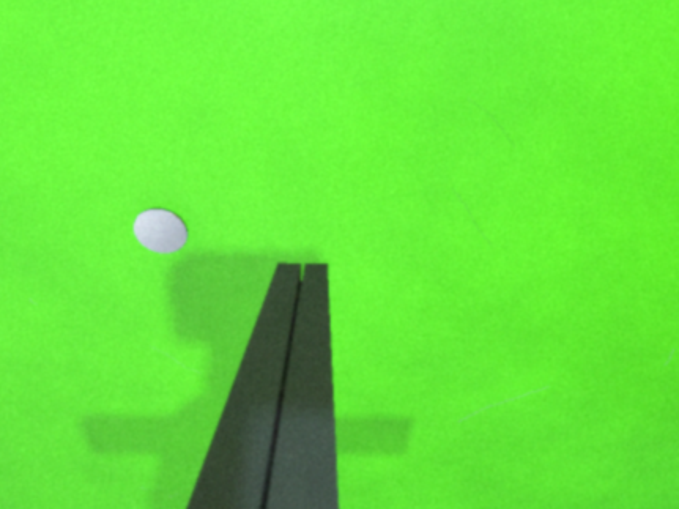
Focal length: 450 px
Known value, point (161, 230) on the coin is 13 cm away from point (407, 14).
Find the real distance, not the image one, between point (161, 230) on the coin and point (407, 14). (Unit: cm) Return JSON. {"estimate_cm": 13}
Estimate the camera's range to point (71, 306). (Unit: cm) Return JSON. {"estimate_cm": 21.7}
